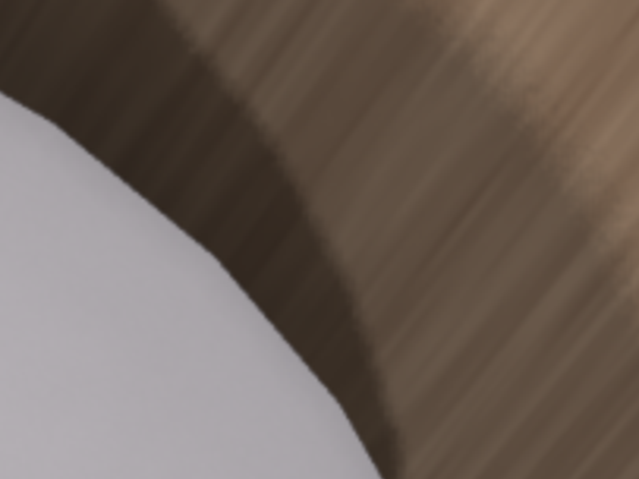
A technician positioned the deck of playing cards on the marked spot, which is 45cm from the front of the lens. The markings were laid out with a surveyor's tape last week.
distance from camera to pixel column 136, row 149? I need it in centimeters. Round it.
15
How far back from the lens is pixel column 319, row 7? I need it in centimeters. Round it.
15
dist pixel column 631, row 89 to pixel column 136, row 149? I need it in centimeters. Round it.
5
